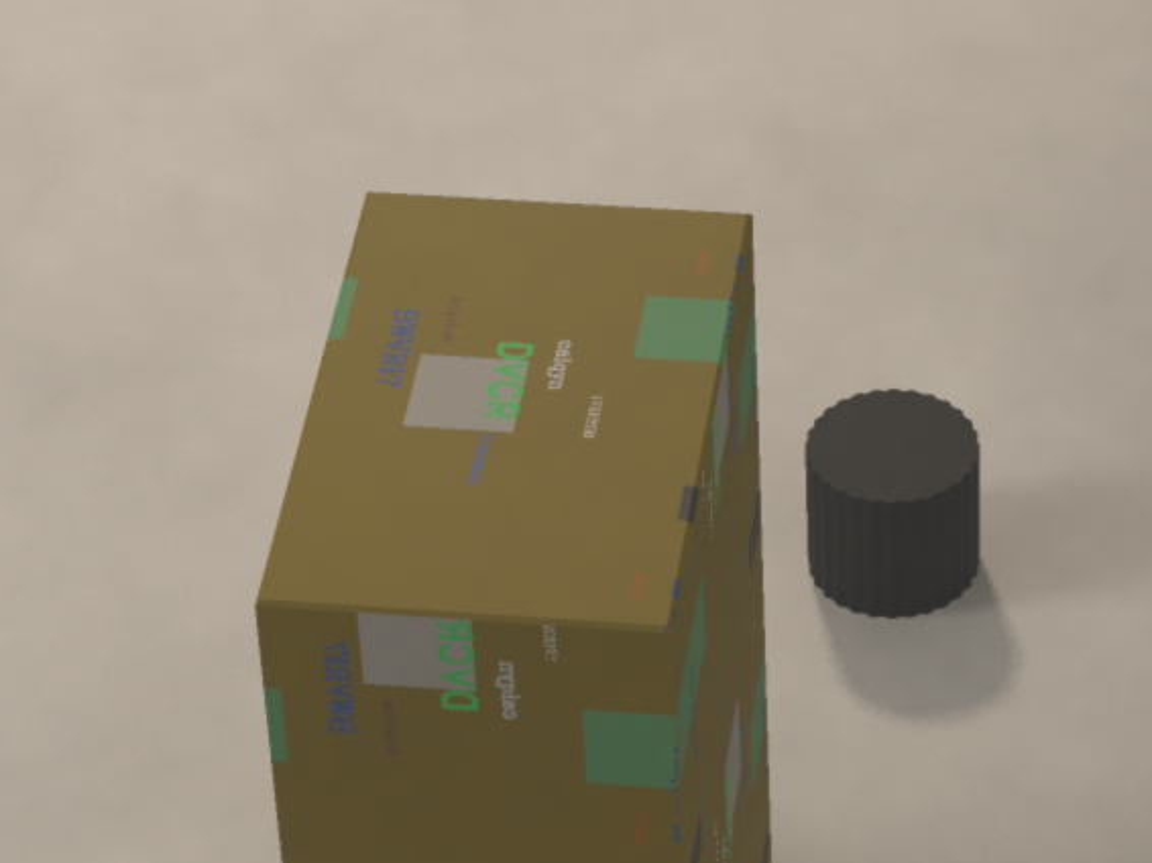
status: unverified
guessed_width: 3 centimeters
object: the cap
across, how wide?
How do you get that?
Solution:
Depth ≈ 116.7 cm
Edge pixels: (807, 503), (977, 503)
Size in the image = 977 - 807 = 170 px
Focal length ≈ 6050 px
Real size = depth × size in the image / focal length = 116.7 × 170 / 6050 = 3.3 cm
